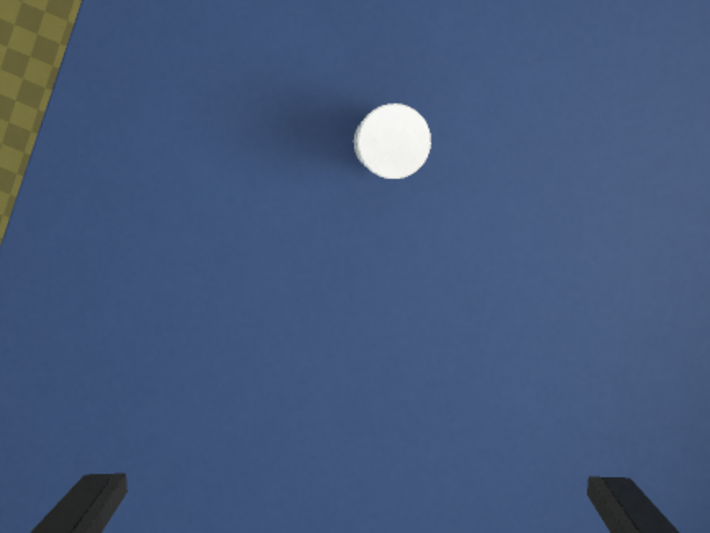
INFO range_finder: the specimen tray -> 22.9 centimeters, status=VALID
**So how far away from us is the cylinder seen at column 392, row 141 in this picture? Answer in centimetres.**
33.4 centimeters

